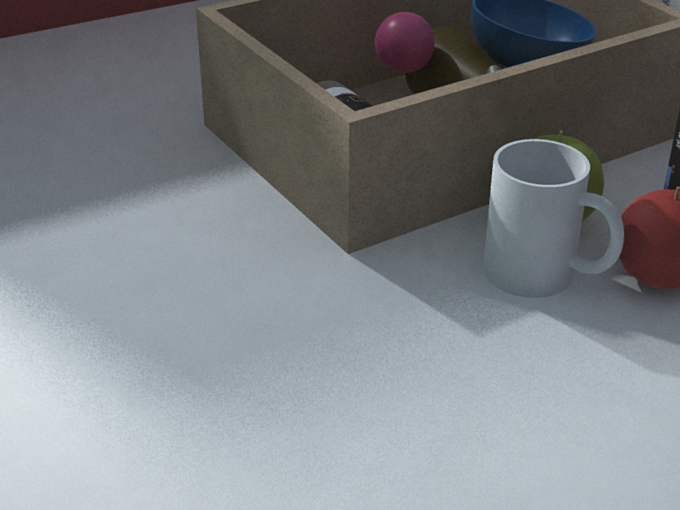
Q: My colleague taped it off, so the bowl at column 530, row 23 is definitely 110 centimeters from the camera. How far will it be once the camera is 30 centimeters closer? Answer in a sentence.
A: That would be 80 centimeters.
